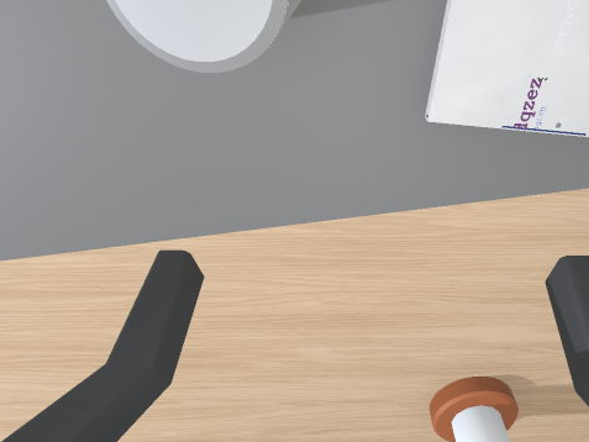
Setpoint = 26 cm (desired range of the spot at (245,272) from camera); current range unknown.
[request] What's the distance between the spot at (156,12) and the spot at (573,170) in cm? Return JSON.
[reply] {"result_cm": 28.3}
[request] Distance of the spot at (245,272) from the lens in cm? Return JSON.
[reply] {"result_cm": 34.9}
